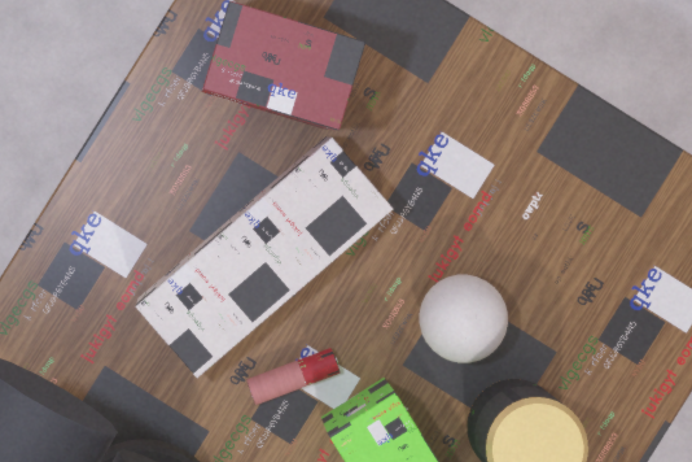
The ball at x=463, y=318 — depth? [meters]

1.49 metres

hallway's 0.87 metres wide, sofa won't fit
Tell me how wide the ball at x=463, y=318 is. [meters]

0.06 metres

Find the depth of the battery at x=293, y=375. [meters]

1.54 metres

